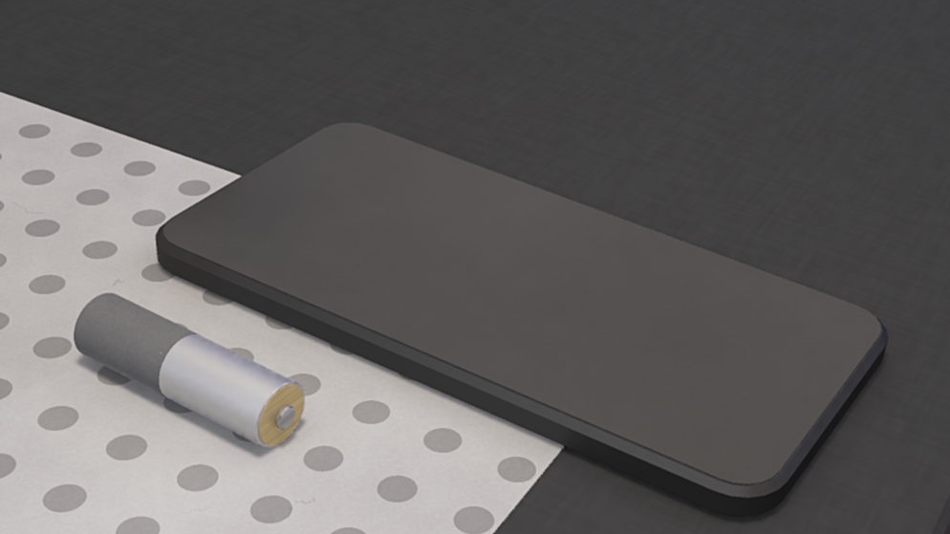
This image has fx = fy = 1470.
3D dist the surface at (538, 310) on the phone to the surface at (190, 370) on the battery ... 76 mm
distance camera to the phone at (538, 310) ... 326 mm
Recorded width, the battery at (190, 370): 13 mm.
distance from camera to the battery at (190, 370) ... 271 mm
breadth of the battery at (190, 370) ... 13 mm
